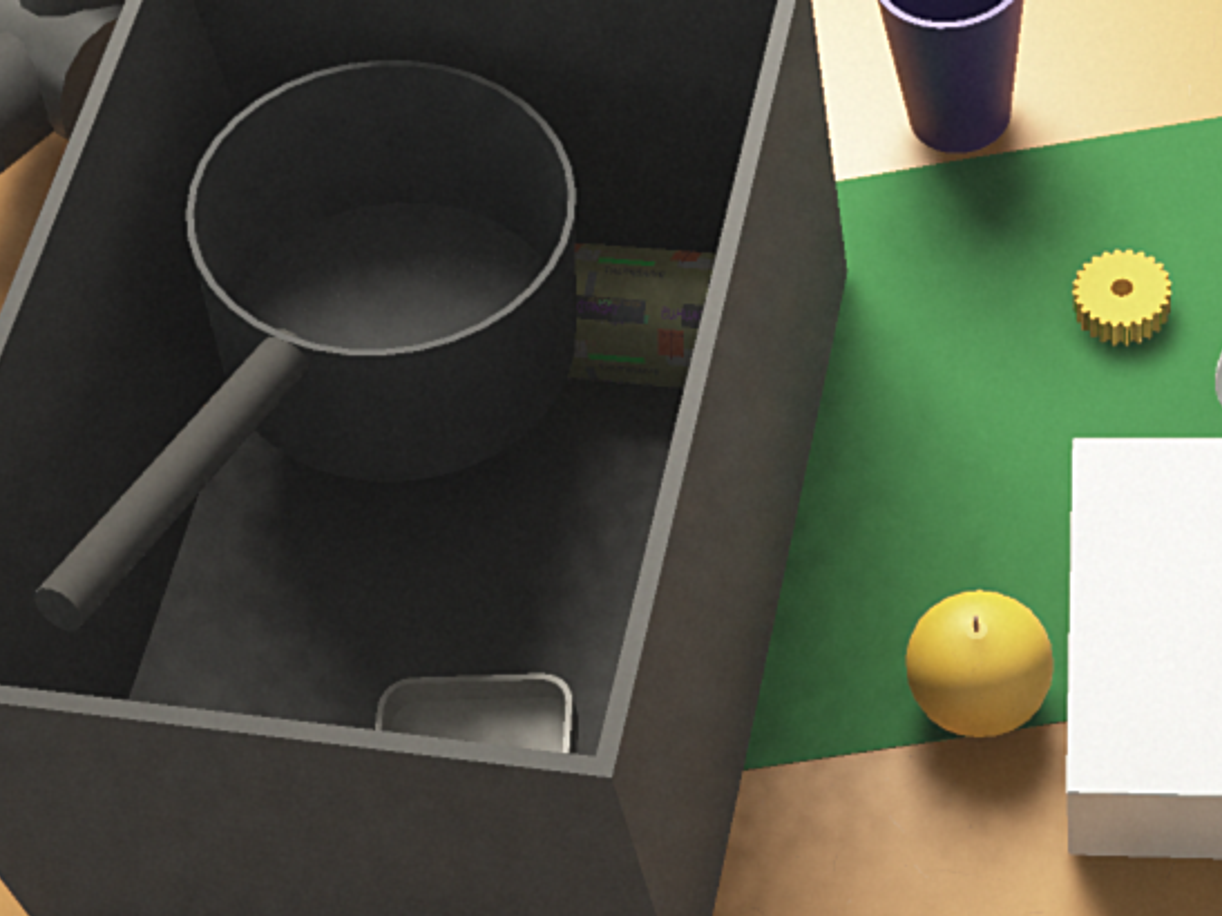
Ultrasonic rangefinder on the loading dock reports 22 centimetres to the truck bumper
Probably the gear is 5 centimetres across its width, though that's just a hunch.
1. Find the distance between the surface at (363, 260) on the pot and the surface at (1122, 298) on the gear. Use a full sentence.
The distance from the surface at (363, 260) on the pot to the surface at (1122, 298) on the gear is 36 centimetres.
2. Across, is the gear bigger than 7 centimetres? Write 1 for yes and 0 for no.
0
